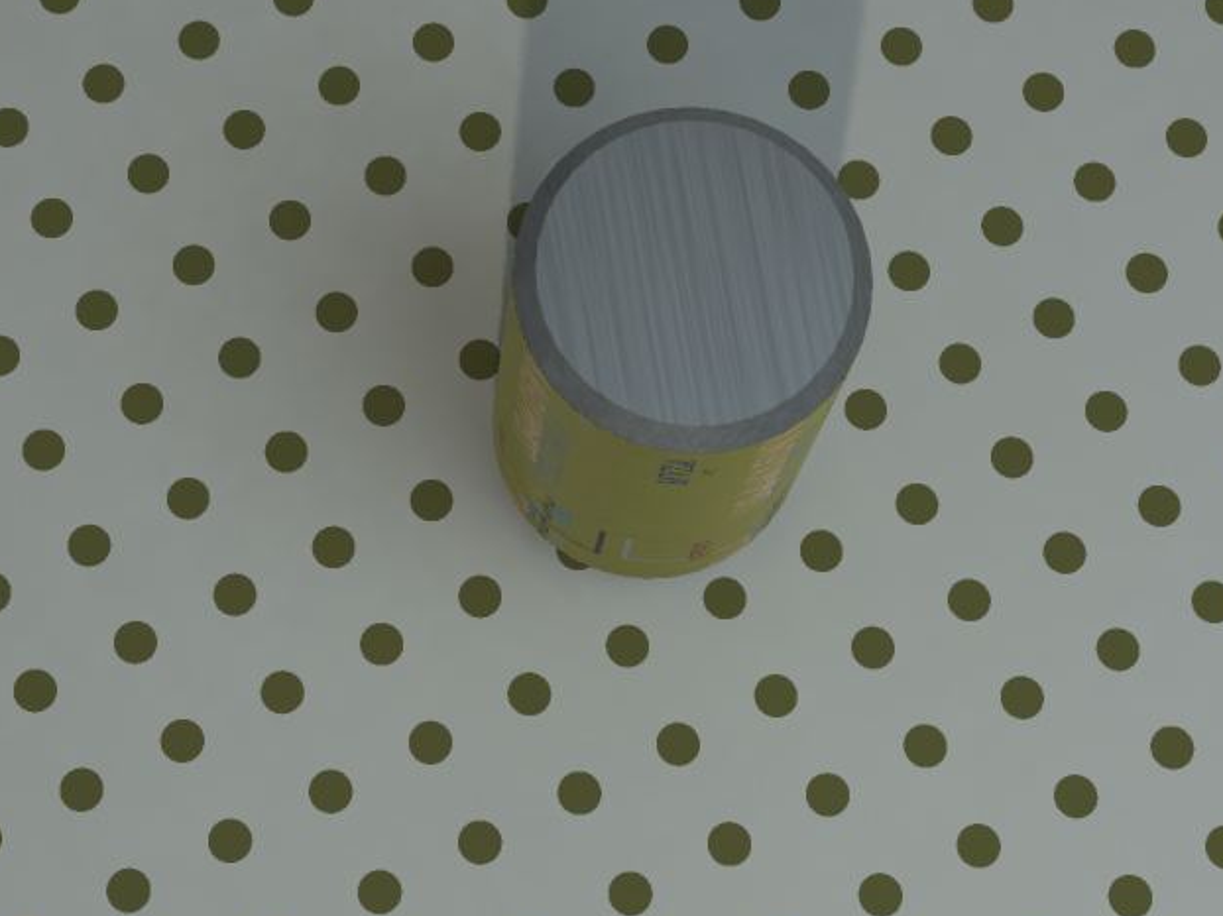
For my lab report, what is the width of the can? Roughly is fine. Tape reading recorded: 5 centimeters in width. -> 5 centimeters
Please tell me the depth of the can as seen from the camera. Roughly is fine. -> 52 centimeters
